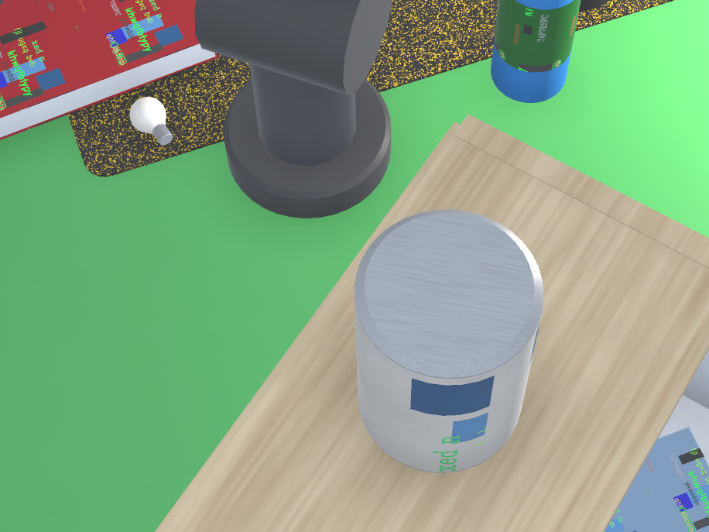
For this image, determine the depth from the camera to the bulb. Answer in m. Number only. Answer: 1.082
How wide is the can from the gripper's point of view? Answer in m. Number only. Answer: 0.072
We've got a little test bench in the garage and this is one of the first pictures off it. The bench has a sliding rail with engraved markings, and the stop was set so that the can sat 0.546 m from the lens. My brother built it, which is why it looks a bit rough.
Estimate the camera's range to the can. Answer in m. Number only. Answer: 0.546
